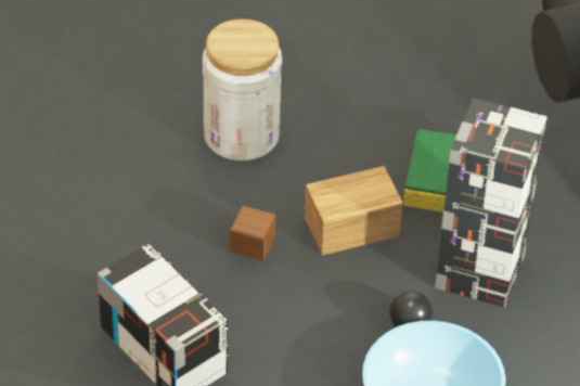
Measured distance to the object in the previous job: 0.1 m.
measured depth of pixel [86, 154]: 2.3 m
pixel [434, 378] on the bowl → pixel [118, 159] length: 0.4 m
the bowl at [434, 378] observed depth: 2.1 m
